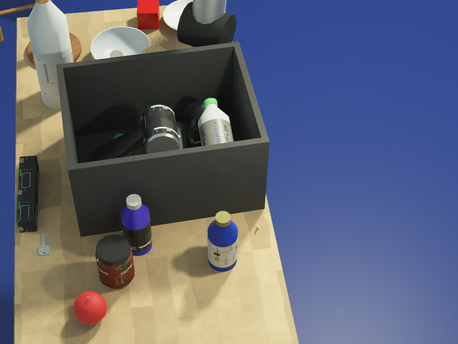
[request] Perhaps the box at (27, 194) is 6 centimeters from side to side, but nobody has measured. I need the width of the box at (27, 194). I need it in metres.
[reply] 0.04
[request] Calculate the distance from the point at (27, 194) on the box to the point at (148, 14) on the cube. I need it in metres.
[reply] 0.63
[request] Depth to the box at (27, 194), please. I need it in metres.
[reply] 1.89
